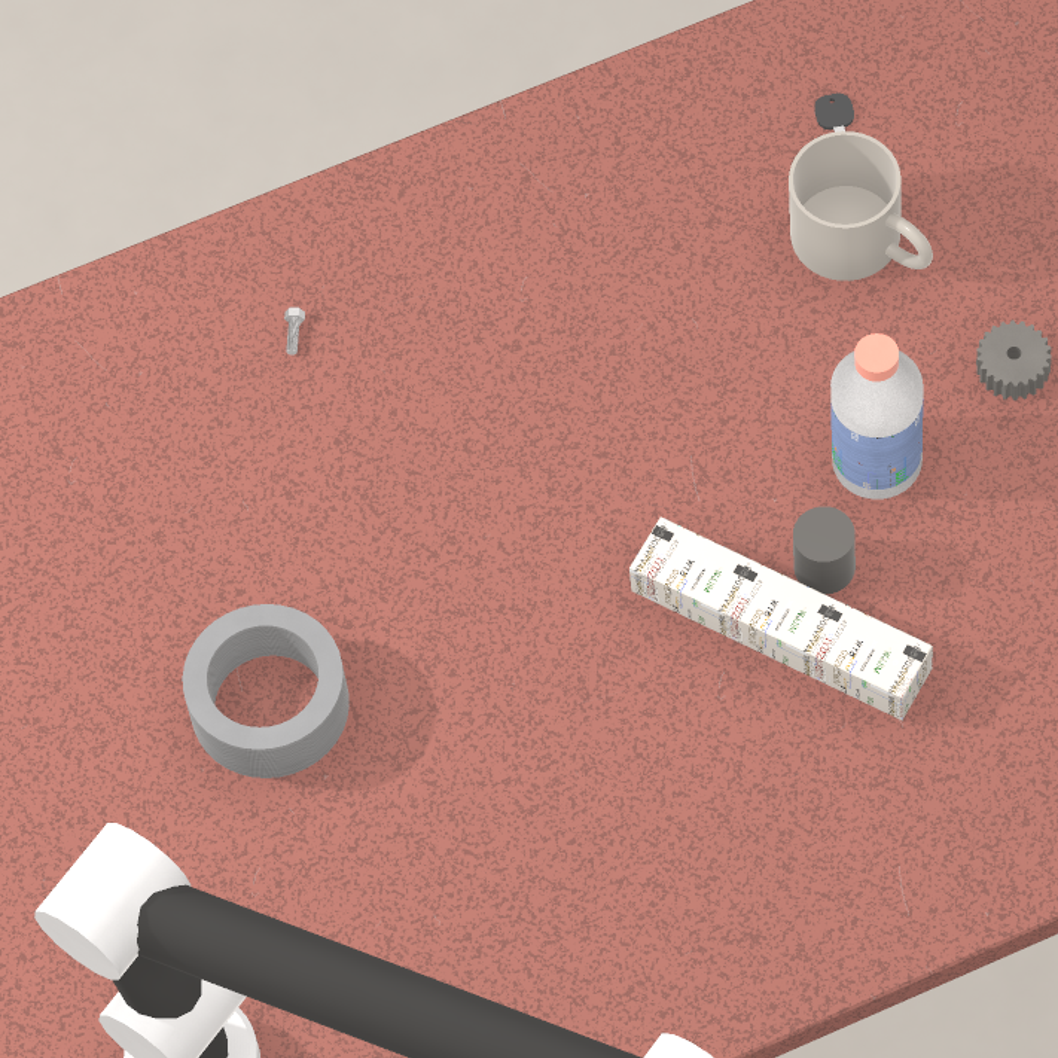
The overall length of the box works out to 22 centimeters.
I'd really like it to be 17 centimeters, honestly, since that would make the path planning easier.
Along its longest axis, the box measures 22 centimeters.
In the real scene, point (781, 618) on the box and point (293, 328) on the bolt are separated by 42 centimeters, point to point.
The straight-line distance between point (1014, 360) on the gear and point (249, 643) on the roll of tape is 57 centimeters.
